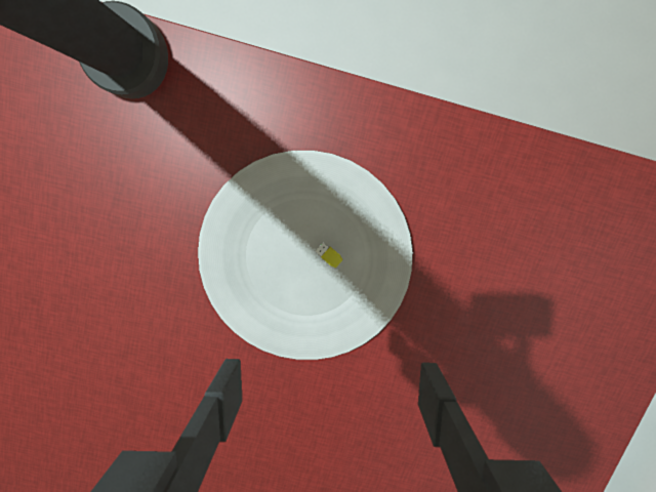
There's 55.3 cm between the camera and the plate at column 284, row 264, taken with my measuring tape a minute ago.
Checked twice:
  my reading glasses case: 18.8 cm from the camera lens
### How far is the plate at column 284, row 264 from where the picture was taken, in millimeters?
553 mm

